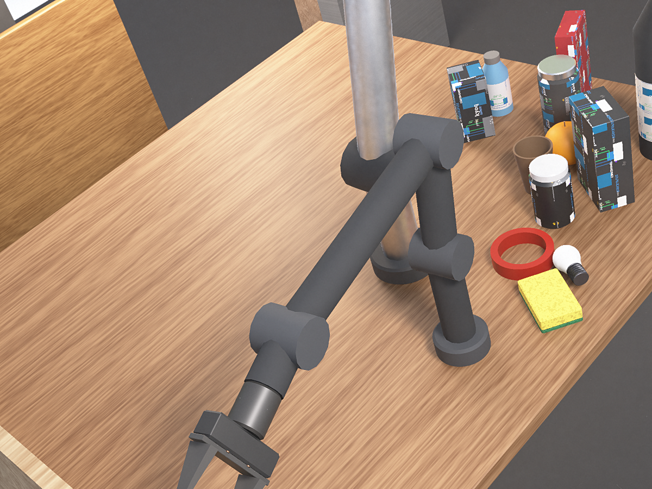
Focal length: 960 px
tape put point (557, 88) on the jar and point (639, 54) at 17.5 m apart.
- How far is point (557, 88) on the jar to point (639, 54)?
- It looks closer to 17.5 cm, so I'd double-check that 17.5 m.
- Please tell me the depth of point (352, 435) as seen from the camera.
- About 134.4 cm.
